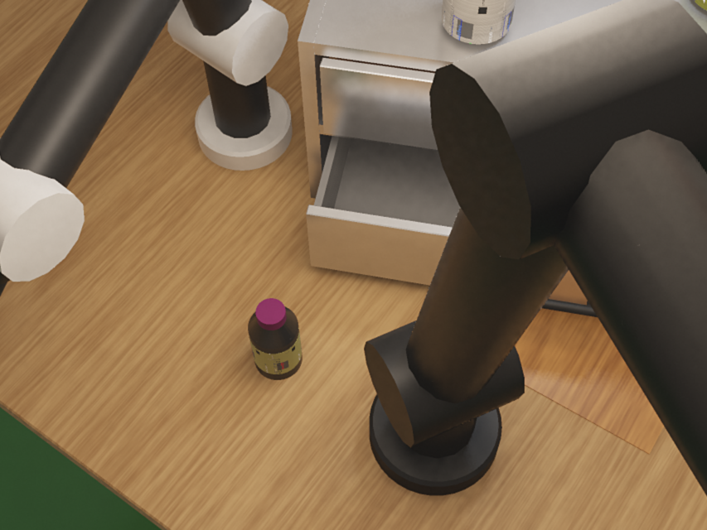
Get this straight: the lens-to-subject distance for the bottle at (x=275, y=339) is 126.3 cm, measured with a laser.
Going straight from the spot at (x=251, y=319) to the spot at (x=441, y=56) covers 39.5 cm.
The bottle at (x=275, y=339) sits 126.3 cm from the camera.
